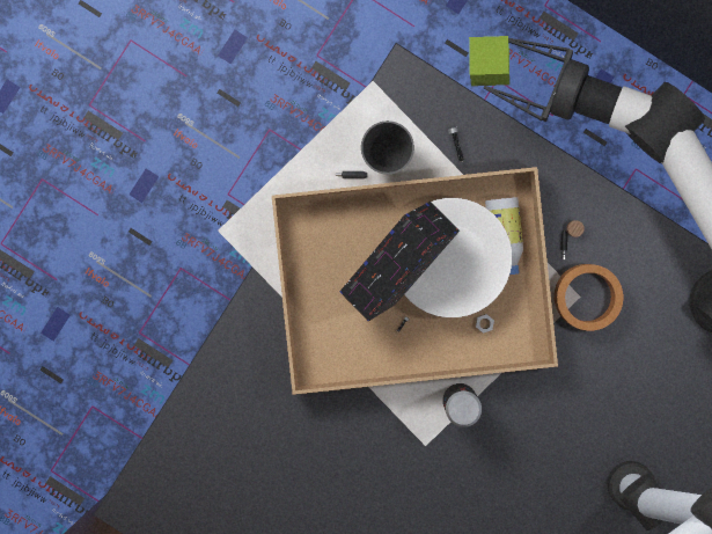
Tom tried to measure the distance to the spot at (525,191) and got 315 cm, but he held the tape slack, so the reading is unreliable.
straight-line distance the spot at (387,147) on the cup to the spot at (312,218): 16 cm
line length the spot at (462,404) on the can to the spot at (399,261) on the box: 23 cm
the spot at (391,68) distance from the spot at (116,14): 88 cm
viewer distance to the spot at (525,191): 253 cm
